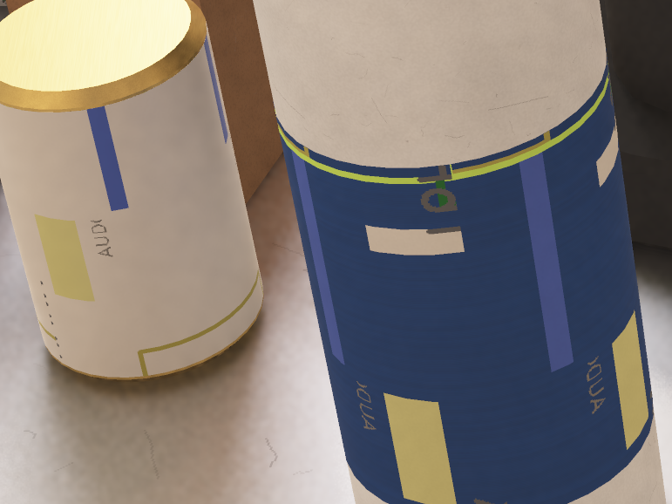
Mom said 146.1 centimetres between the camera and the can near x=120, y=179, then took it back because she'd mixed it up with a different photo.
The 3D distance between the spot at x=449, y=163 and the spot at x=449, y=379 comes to 6.8 centimetres.
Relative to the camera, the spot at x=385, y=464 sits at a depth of 84.4 centimetres.
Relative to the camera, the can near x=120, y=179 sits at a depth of 94.2 centimetres.
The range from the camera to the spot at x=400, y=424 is 83 centimetres.
